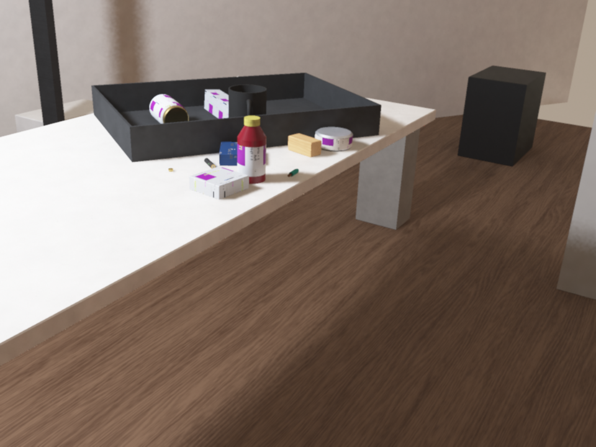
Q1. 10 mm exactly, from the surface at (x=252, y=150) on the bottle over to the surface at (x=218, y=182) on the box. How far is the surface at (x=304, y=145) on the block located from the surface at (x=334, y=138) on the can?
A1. It's about 8cm.

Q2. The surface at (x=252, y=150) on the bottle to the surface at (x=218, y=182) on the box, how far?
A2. About 10cm, going by the photo. Is 10 mm a typo?

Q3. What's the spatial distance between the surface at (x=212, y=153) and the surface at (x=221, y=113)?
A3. Around 25cm.

